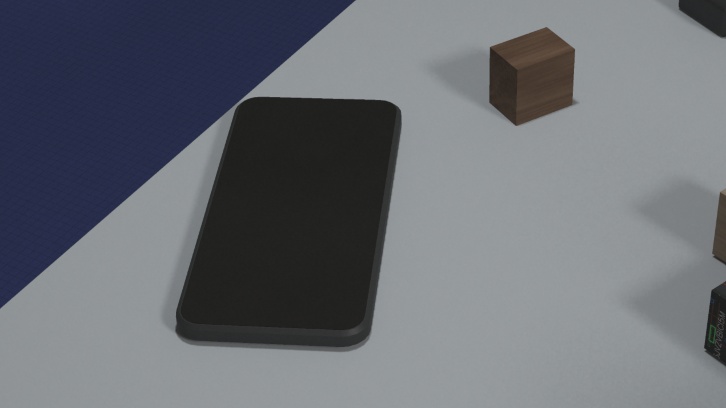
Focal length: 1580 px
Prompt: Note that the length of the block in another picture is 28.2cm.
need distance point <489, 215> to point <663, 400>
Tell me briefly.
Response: Straight line: 11.8cm.

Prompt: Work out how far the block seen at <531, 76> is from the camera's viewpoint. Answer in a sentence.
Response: Its depth is about 66.8cm.

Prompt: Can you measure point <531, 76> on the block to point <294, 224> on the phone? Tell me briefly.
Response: Close to 12.5cm.

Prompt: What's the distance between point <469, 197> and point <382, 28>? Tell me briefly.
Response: 13.5cm or so.

